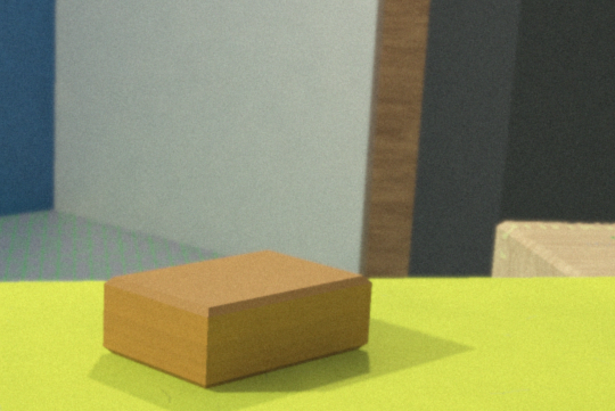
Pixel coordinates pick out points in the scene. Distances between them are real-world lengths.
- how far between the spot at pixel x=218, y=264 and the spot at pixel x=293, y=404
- 2 in
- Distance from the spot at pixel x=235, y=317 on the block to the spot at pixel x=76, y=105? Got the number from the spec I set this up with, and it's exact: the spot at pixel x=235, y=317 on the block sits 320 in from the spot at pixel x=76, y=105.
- 320 in
